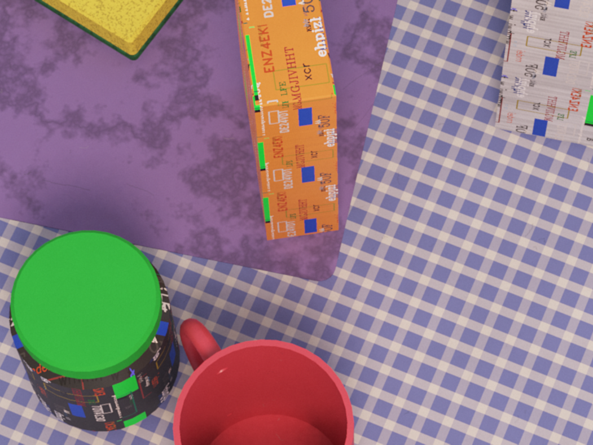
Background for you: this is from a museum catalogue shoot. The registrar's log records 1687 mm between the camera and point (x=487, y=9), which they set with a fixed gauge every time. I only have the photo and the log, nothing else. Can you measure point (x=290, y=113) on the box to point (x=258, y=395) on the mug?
approximately 206 mm

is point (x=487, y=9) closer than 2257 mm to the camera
yes

